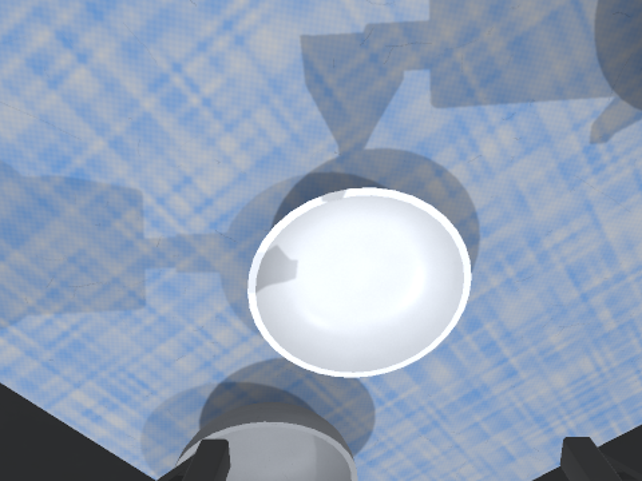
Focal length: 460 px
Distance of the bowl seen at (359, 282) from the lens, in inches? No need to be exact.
That's 8 in.
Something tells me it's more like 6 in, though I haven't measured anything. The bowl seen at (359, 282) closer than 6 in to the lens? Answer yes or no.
No
